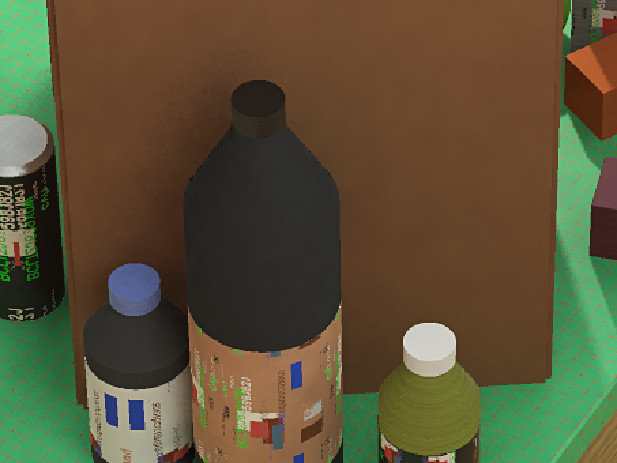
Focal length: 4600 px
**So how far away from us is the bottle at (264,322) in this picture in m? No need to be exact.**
about 2.6 metres

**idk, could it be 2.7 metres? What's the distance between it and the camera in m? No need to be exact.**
about 2.6 metres

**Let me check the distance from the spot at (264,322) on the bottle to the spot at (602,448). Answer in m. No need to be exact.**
about 1.1 metres

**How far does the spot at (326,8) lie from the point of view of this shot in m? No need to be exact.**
about 2.6 metres

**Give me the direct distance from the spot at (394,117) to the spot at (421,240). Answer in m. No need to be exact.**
about 0.1 metres

